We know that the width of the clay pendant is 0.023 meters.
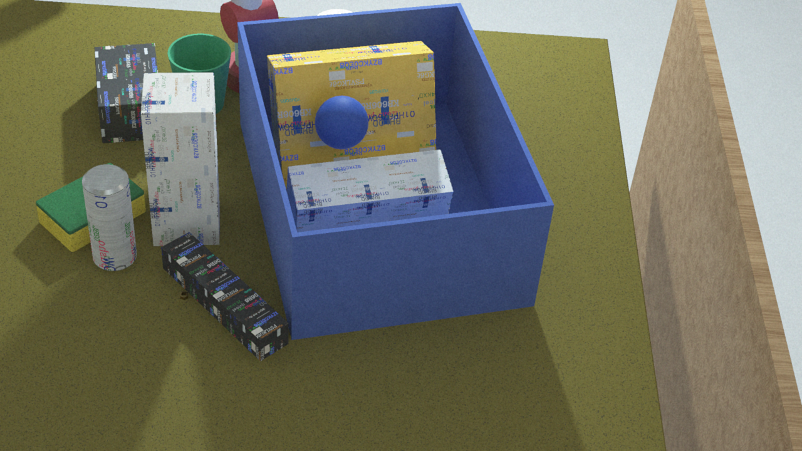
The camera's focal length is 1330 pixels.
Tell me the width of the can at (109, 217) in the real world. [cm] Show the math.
Distance from the camera ≈ 156.1 cm
Edge pixels: (88, 220), (132, 214)
Apparent size = √((132 − 88)² + (220 − 214)²) = 44 px
True size = distance from the camera × apparent size ÷ focal length = 156.1 × 44 ÷ 1330 = 5.2 cm
